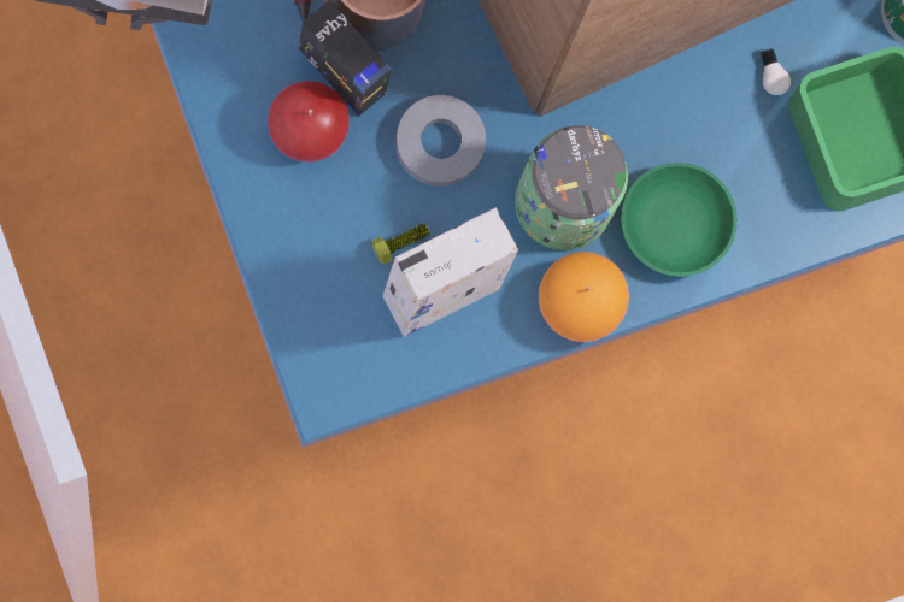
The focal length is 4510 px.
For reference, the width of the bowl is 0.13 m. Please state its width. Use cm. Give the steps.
True size = 13.0 cm, as given
So the width is 13.0 cm.
